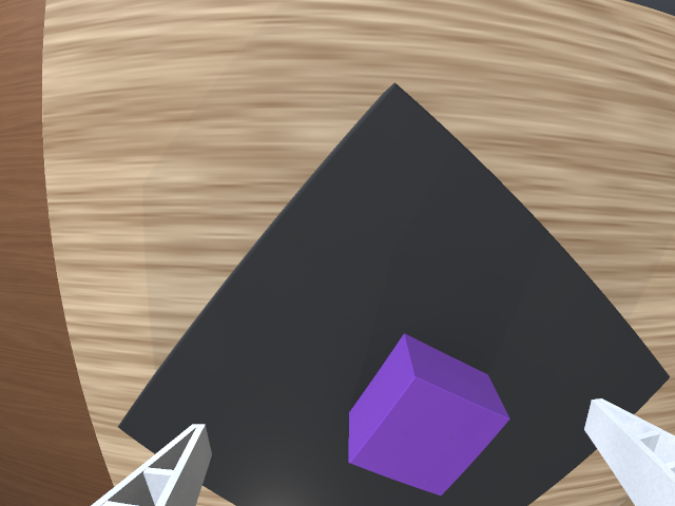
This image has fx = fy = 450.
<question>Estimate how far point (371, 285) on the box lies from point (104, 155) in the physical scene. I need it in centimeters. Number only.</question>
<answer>13.2</answer>
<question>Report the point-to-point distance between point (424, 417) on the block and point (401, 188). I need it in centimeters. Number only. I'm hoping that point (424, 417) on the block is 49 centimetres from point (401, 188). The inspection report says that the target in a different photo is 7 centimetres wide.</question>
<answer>6.9</answer>
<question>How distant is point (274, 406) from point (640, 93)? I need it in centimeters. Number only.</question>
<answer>20.6</answer>
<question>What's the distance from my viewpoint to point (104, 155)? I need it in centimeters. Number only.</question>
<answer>17.9</answer>
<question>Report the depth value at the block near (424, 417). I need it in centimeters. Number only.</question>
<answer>12.5</answer>
